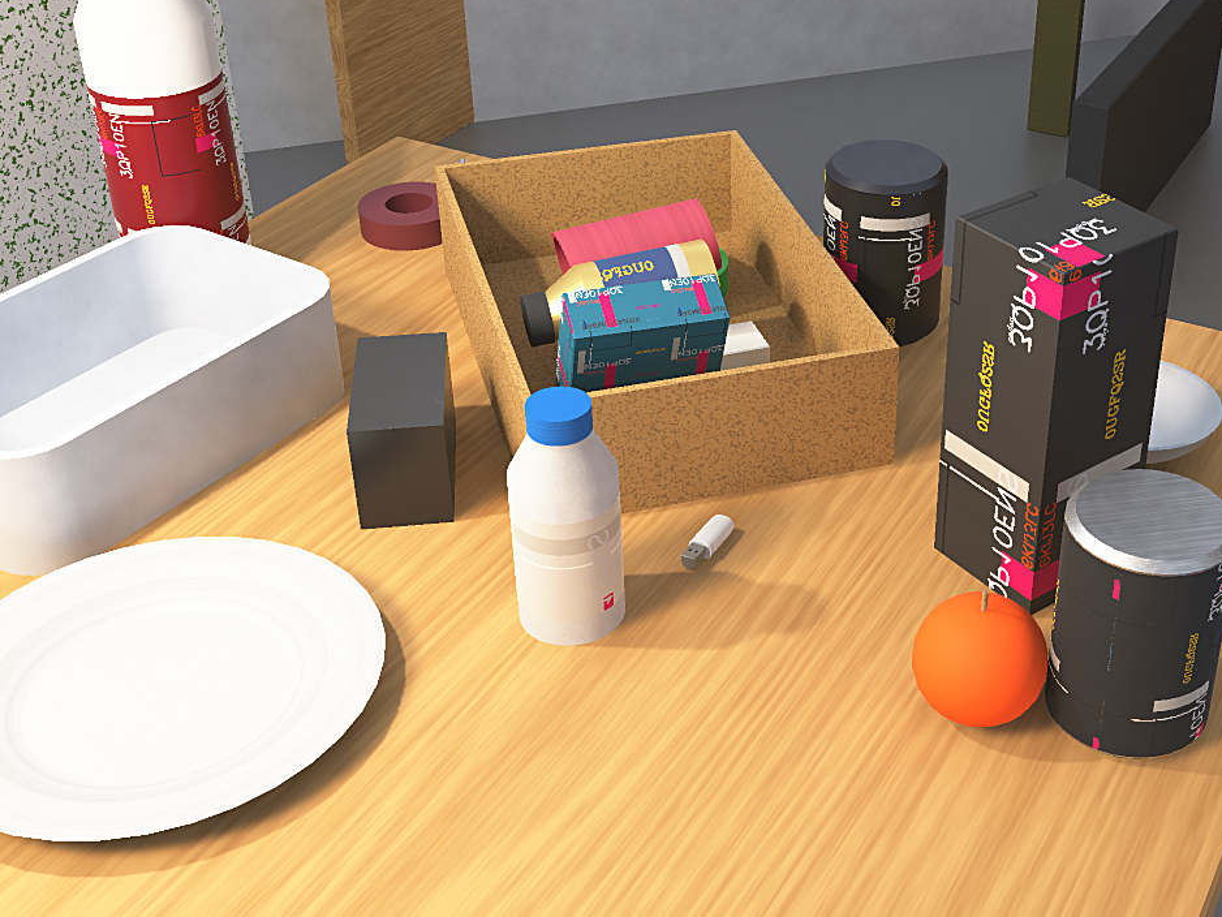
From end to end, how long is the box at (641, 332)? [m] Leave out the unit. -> 0.089
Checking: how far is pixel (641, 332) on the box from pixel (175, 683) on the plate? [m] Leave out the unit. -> 0.279
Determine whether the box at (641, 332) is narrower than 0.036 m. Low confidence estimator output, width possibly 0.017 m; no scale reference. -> No
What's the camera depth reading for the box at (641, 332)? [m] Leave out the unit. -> 0.898
